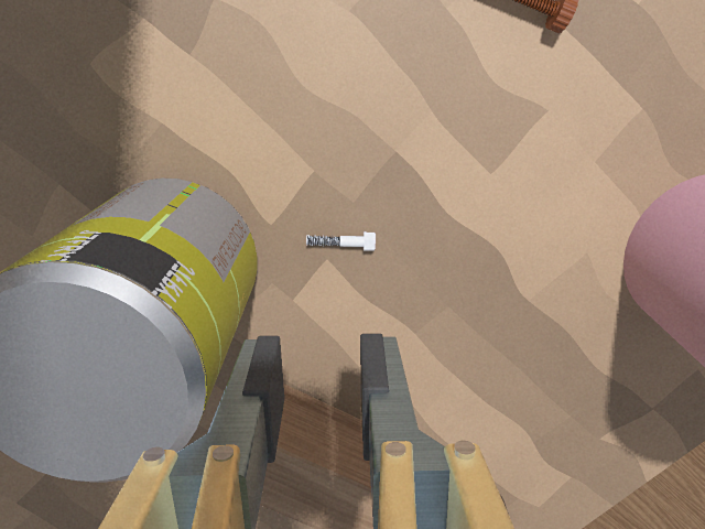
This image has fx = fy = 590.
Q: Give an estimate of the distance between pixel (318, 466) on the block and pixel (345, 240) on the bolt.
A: Approximately 99 millimeters.
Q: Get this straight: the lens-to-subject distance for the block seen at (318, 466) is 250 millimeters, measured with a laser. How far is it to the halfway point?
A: 125 millimeters.
